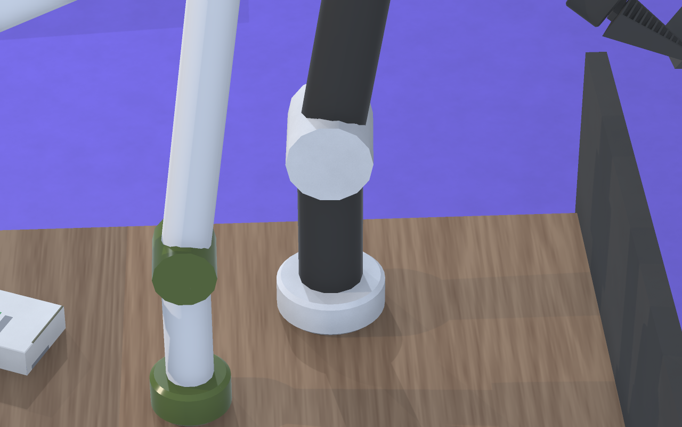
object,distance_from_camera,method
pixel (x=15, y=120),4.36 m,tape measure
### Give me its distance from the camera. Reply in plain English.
Relative to the camera, pixel (x=15, y=120) sits at a depth of 4.36 m.

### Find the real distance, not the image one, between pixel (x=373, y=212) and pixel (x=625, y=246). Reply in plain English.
As the crow flies, pixel (x=373, y=212) to pixel (x=625, y=246) is 1.79 m.

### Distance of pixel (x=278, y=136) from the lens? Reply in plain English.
Measured from the camera, pixel (x=278, y=136) is 4.31 m away.

